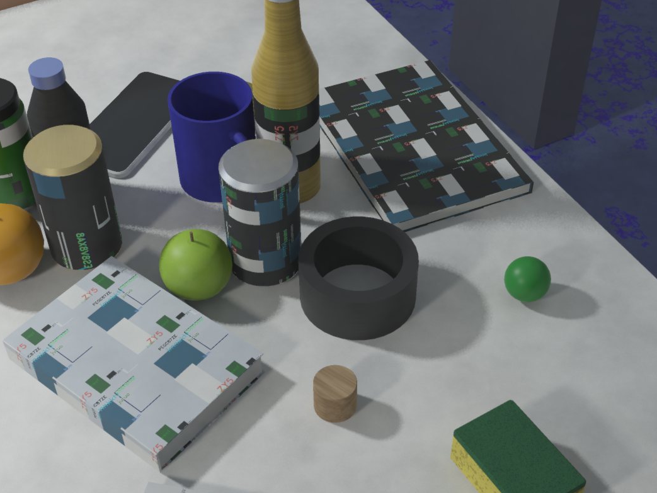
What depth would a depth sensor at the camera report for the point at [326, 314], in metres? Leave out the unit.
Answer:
0.862
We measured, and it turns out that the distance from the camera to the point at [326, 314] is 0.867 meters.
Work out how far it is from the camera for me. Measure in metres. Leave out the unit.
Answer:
0.867
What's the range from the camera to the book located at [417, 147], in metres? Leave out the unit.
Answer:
1.034
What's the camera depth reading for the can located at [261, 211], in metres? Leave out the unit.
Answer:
0.852
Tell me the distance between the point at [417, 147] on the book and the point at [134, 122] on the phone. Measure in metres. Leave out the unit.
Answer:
0.297
